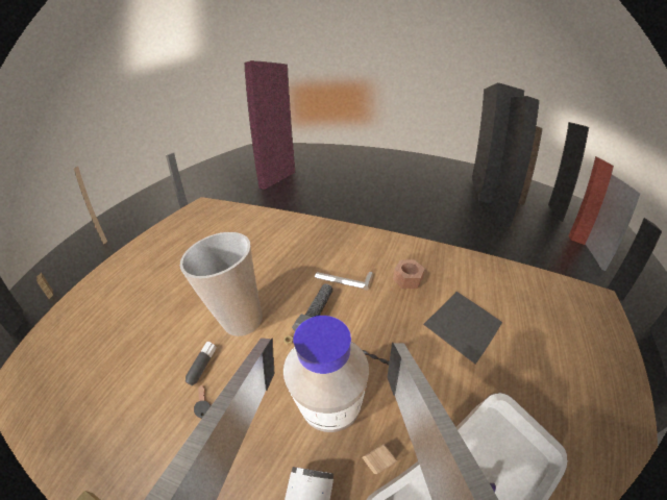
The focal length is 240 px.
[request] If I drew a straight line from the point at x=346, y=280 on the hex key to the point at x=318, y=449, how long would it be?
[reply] Estimated: 21.4 cm.
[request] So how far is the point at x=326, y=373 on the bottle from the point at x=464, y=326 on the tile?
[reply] Close to 21.6 cm.
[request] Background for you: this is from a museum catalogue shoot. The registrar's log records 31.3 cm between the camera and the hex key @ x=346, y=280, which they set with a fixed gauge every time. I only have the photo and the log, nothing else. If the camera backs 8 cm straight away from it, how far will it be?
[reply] It works out to 39.3 cm.
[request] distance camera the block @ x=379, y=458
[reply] The depth is 12.8 cm.
